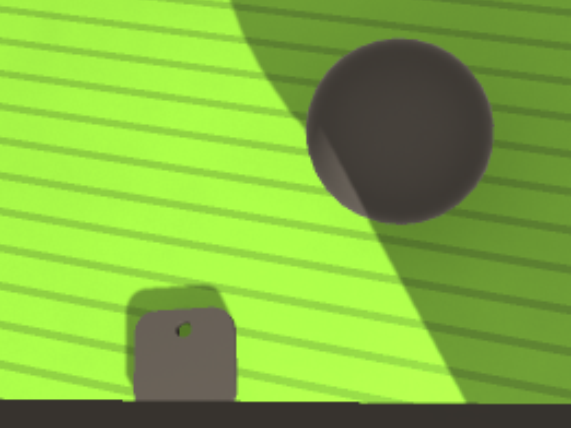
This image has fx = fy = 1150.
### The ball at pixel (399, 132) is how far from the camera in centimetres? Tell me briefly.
The ball at pixel (399, 132) is at a depth of 24.3cm.

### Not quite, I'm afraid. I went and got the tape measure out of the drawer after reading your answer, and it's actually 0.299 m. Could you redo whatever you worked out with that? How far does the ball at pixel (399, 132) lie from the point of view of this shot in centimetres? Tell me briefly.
Along the camera's viewing axis, the ball at pixel (399, 132) is 29.9cm out.

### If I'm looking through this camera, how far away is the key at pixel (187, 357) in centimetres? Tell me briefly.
Relative to the camera, the key at pixel (187, 357) sits at a depth of 33.9cm.

